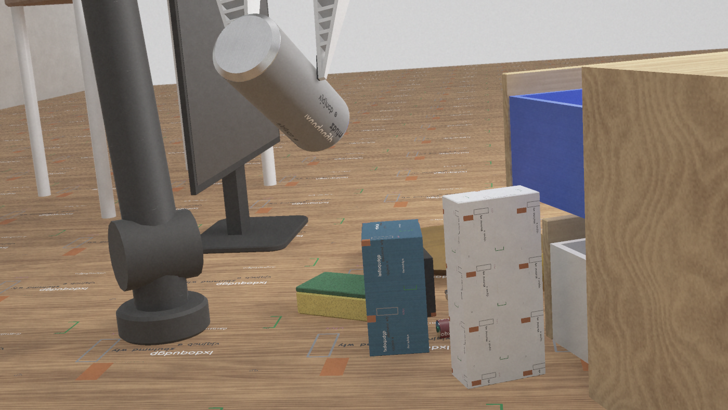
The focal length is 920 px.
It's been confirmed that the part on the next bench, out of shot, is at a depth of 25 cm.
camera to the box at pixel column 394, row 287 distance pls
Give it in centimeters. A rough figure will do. 98
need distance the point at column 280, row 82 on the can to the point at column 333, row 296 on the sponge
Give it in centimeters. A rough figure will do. 52
